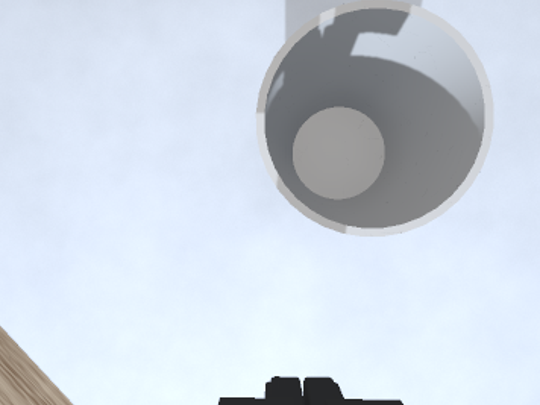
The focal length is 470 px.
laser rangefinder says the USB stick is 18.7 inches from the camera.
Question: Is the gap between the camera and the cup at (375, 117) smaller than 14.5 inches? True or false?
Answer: true

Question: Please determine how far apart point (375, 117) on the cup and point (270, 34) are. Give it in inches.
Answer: 3 inches

